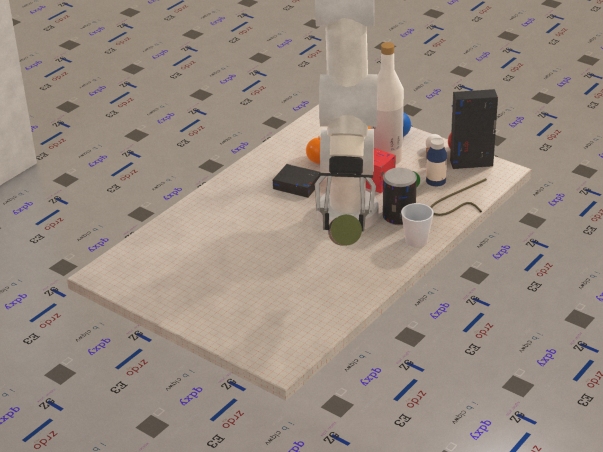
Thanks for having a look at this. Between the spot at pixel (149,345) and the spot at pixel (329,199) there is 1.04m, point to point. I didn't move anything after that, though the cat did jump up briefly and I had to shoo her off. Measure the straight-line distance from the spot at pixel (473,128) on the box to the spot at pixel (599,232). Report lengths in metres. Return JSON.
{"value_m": 1.27}
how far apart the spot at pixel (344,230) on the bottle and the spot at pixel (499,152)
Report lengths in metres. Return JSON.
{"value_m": 2.15}
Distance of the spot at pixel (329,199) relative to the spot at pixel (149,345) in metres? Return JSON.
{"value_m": 1.04}
